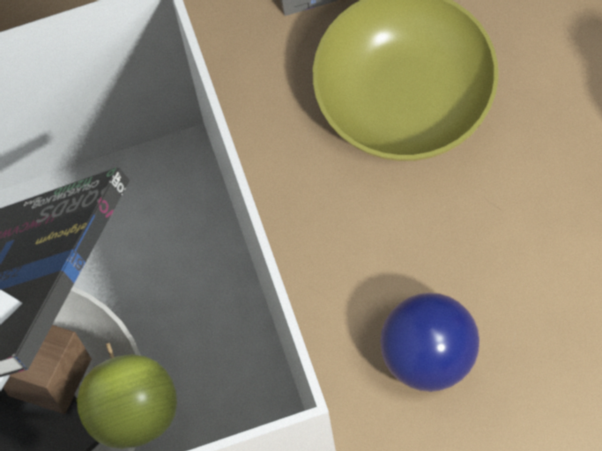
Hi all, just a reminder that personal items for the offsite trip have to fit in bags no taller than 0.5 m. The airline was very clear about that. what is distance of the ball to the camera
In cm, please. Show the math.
Real span ≈ 6.5 cm
Edges: (395, 307), (464, 376)
Apparent span = sqrt((464 - 395)^2 + (376 - 307)^2) = 98 px
Focal length ≈ 2430 px
Depth = focal length * real span / apparent span = 2430 * 6.5 / 98 = 161.2 cm
